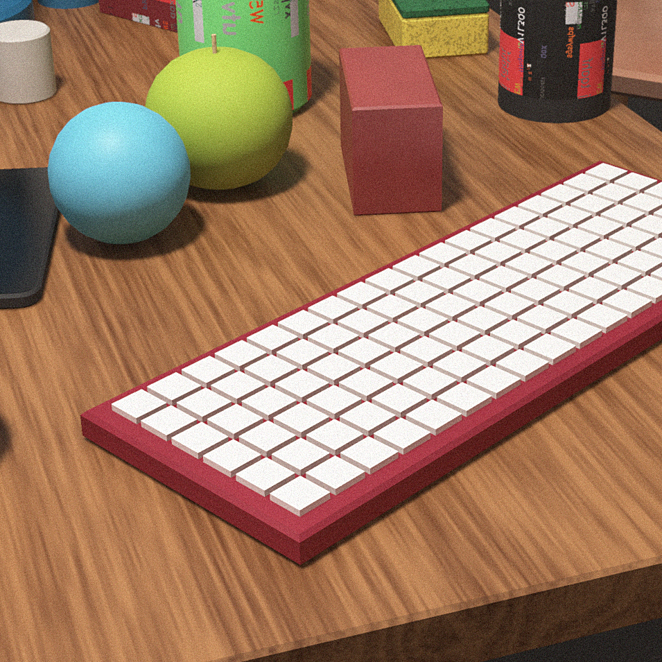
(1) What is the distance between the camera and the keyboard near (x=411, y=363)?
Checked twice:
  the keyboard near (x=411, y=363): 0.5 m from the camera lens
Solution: 0.5 m from the camera.
